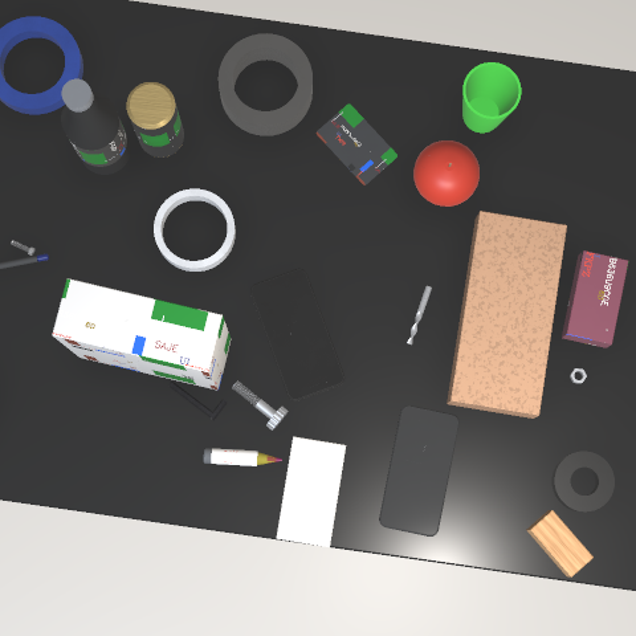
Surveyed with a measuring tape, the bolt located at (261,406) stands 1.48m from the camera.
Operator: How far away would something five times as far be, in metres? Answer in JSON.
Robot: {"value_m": 7.4}
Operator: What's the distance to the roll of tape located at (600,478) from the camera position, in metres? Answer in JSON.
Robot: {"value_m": 1.47}
